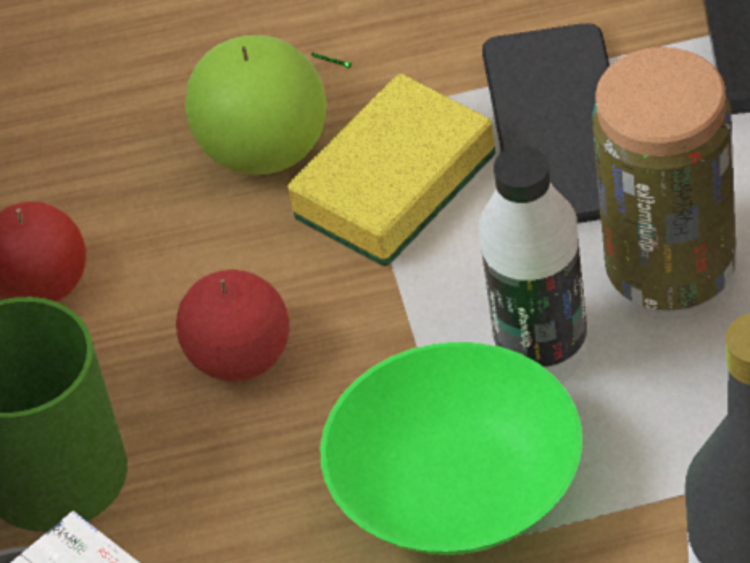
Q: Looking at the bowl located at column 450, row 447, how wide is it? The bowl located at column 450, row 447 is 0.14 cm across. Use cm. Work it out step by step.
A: 0.14 cm can't be right, so I'll go by the picture.
Distance from the camera: about 178.6 cm
Endpoints: (321, 448), (581, 448)
Apparent span = 581 - 321 = 260 px
Focal length: about 3220 px
True span = distance from the camera * apparent span / focal length = 178.6 * 260 / 3220 = 14.4 cm
